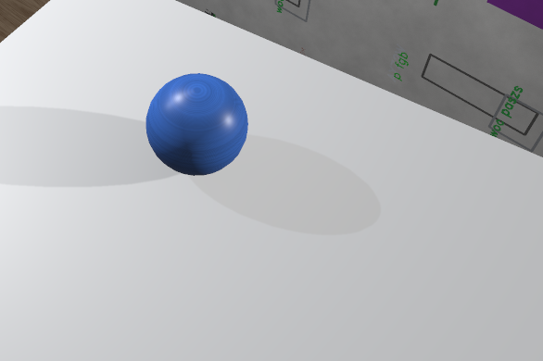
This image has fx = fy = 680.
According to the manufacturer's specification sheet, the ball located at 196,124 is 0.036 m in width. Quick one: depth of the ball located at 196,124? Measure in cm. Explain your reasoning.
Physical size = 3.6 cm, as given
Edge pixels: (151, 101), (241, 146)
Size in pixels = √((241 - 151)² + (146 - 101)²) = 101 px
Depth = focal length · physical size / size in pixels = 680 · 3.6 / 101 = 24.2 cm
